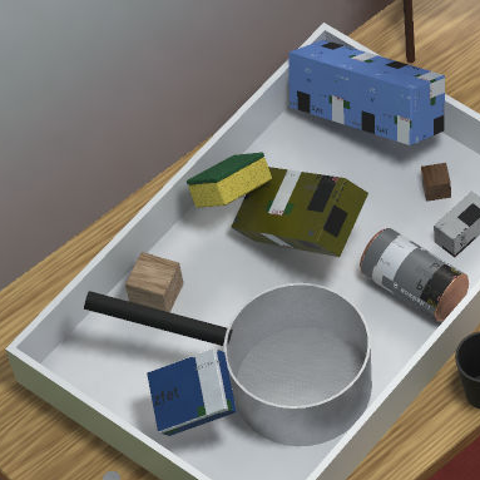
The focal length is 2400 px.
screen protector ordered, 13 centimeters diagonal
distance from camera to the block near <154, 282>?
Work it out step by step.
Real size ≈ 6.2 cm
Endpoints: (130, 275), (180, 289)
Size in the image = √((180 − 130)² + (289 − 275)²) = 52 px
Distance from the camera = focal length × real size ÷ size in the image = 2400 × 6.2 ÷ 52 = 286.2 cm
